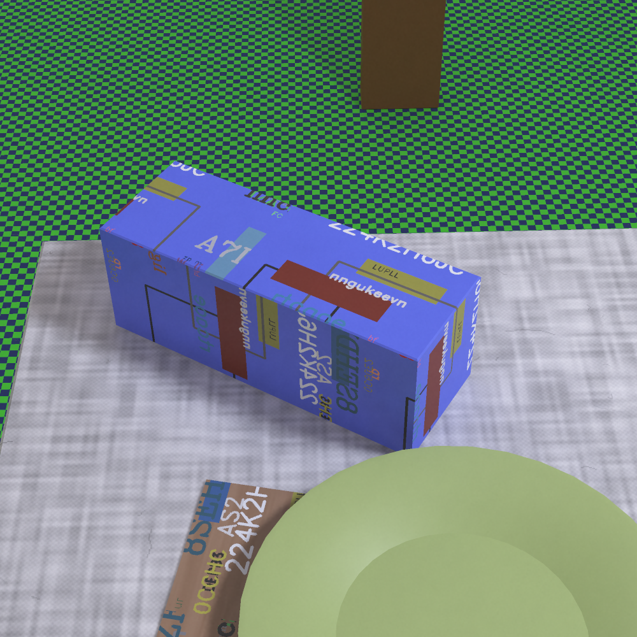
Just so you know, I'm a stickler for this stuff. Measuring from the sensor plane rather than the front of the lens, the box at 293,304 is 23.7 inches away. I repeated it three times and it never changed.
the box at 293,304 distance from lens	23.7 inches.
